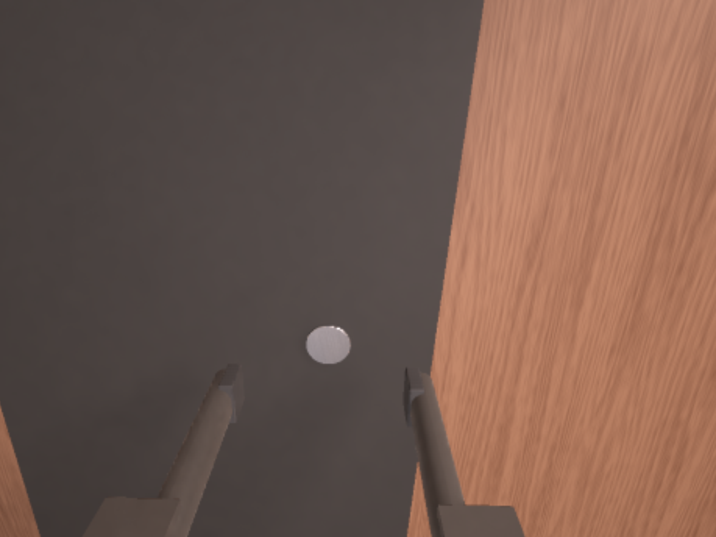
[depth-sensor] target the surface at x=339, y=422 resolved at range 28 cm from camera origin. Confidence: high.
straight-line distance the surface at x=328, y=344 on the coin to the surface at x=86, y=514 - 22.4 cm
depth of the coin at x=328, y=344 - 25.5 cm
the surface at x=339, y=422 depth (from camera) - 28 cm
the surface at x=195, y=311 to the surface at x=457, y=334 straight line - 15 cm
